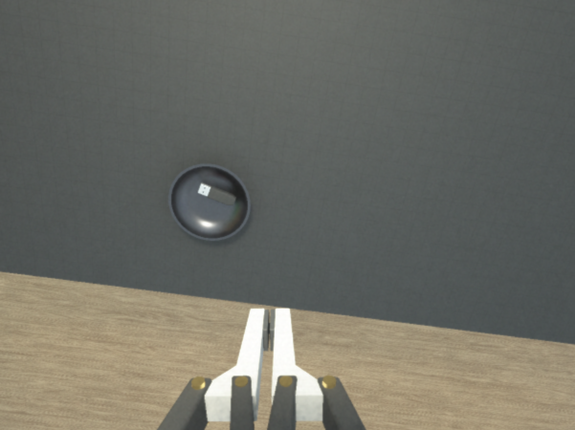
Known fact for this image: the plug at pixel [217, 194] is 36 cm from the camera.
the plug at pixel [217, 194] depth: 36 cm
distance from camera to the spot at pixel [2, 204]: 38 cm
